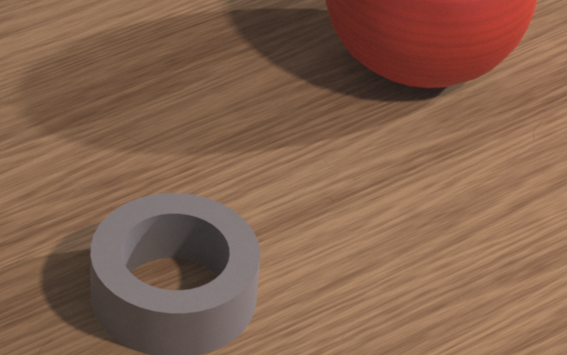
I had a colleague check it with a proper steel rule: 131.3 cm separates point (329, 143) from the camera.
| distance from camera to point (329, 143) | 131.3 cm. |
